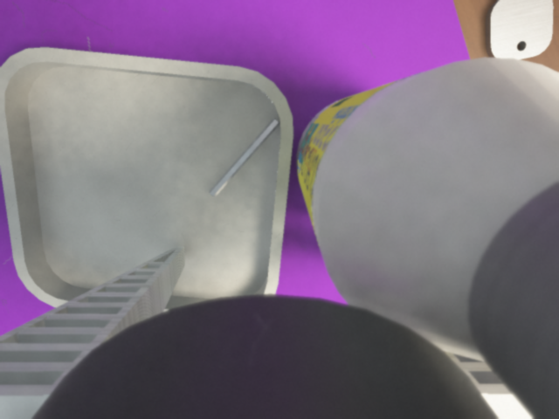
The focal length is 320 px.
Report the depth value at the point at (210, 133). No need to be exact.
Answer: Looks like 14 cm.
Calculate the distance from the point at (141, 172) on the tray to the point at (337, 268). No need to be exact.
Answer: Close to 12 cm.
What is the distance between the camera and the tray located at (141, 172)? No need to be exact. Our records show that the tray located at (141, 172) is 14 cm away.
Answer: That's 14 cm.
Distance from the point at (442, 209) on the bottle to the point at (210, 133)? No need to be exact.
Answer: I get 11 cm.
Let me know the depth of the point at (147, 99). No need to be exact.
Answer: 13 cm from the camera.
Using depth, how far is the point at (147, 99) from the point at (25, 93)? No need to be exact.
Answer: Straight line: 5 cm.
